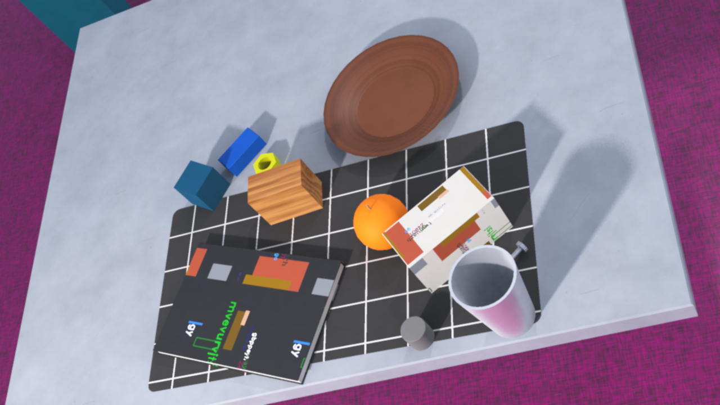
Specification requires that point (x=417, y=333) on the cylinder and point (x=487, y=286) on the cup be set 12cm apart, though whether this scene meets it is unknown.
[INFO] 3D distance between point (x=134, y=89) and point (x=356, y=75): 42.4cm
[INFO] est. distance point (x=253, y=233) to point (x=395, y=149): 22.2cm
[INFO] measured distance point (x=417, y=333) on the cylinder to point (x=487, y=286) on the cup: 9.4cm
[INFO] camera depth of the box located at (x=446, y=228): 105.9cm
